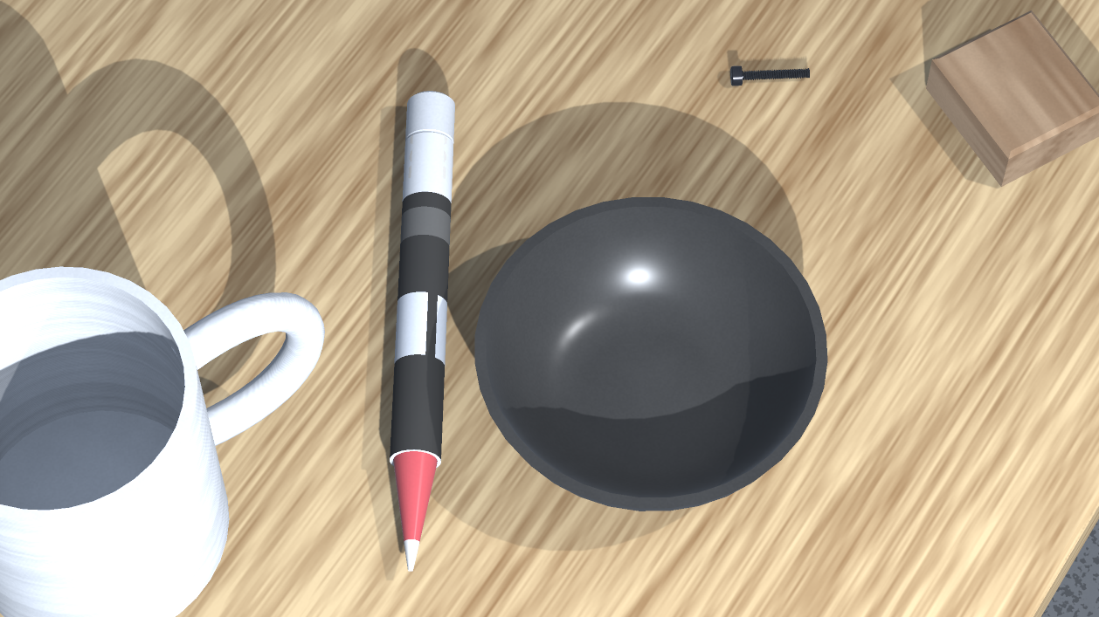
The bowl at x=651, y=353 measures 9.2 centimeters across.
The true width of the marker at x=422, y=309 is 1.3 centimeters.
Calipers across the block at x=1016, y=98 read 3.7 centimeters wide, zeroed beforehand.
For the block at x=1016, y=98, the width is 3.7 centimeters.
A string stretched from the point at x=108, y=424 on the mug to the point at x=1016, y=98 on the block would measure 26.3 centimeters.
